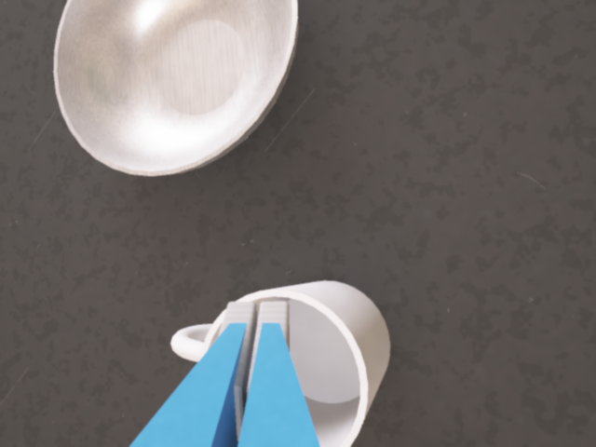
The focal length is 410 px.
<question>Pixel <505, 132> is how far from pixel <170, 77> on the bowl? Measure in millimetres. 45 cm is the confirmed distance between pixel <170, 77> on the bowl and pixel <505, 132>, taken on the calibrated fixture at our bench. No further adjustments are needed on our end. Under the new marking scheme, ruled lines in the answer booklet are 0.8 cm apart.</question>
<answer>I get 450 mm.</answer>
